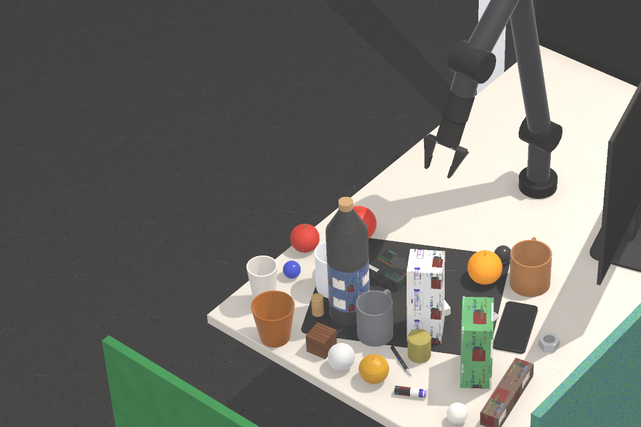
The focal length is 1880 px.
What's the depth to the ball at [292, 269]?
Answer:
It's 4.08 metres away.
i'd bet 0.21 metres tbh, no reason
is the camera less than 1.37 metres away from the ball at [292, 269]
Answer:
No
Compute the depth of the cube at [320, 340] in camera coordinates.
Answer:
Roughly 3.9 metres from the viewpoint.
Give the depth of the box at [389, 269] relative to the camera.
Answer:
Around 4.08 metres.
